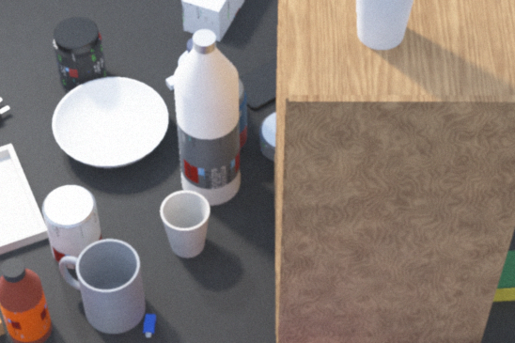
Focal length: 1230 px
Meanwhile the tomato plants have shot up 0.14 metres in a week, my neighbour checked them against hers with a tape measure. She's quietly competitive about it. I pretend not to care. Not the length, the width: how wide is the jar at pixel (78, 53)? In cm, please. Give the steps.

Depth ≈ 190.3 cm
Endpoints: (55, 57), (102, 48)
Apparent size = √((102 − 55)² + (57 − 48)²) = 48 px
Real size = depth × apparent size / focal length = 190.3 × 48 / 1230 = 7.4 cm
